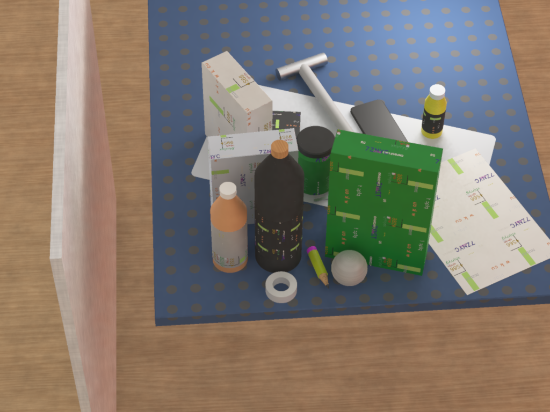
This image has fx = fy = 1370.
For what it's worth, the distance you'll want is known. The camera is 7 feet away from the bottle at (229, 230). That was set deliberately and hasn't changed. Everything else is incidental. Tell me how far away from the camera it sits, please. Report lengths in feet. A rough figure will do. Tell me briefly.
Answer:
The camera is separated from the bottle at (229, 230) by 7 feet.
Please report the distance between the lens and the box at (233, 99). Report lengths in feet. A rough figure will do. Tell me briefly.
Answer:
Measured from the camera, the box at (233, 99) is 7 feet away.
